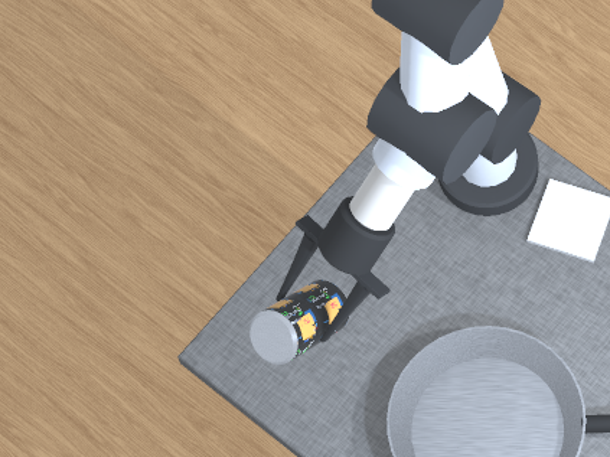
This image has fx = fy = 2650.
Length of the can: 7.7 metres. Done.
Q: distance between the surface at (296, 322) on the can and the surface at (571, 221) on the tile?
~0.46 metres
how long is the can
That 7.7 metres doesn't fit this picture. I'd estimate 0.13 metres.
